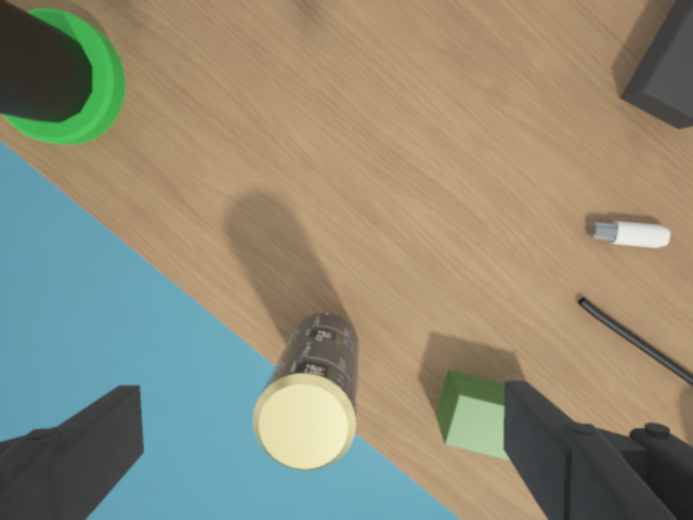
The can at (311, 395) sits 24.7 centimetres from the camera.
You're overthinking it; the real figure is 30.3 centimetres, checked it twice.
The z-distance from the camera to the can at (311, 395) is 30.3 centimetres.
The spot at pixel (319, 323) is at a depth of 42.3 centimetres.
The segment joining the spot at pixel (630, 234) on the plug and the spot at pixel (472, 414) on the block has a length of 20.7 centimetres.
